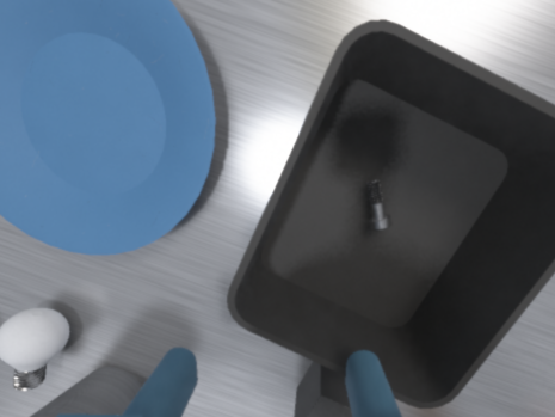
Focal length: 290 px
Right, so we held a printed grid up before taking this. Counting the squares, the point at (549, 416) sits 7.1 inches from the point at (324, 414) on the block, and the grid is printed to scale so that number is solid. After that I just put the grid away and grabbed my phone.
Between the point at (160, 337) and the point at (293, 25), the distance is 9.2 inches.
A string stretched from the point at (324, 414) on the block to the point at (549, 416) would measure 7.1 inches.
